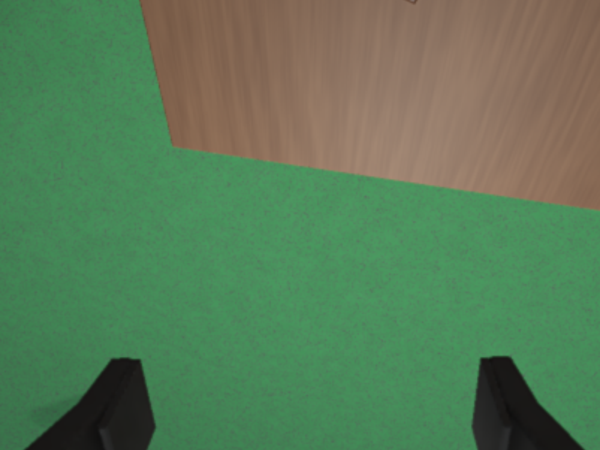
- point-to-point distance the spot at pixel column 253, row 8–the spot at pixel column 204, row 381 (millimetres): 2492
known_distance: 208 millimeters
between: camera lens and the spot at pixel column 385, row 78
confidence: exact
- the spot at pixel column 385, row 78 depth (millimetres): 208
